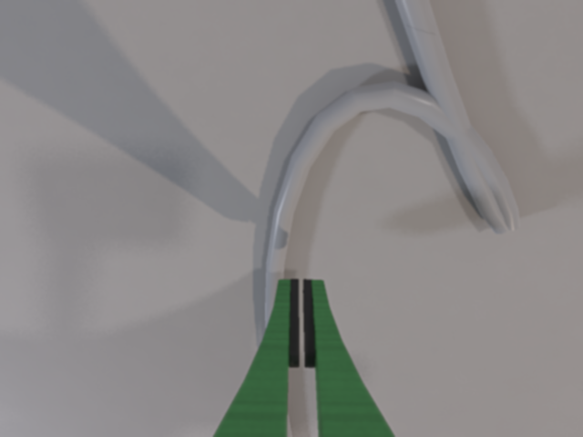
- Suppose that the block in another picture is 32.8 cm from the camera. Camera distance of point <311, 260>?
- 11.5 cm
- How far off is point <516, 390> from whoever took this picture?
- 13.5 cm
